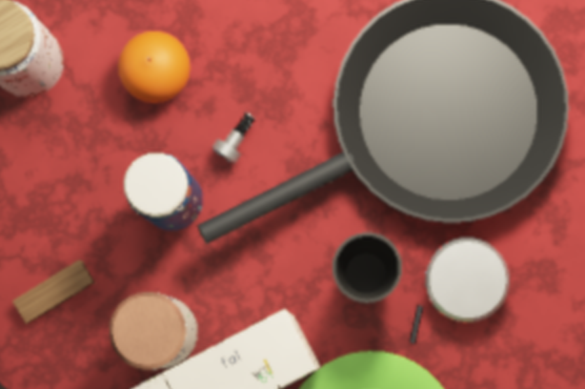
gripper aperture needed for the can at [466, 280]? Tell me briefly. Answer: The width of the can at [466, 280] is 0.08 m.
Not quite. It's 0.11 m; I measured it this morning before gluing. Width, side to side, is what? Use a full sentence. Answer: The physical width of the can at [466, 280] comes out to 0.11 m.
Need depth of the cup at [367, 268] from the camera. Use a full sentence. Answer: The z-distance from the camera to the cup at [367, 268] is 1.97 m.
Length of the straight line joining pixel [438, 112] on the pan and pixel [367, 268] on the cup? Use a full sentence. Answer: The vector from pixel [438, 112] on the pan to pixel [367, 268] on the cup has a length of 0.24 m.
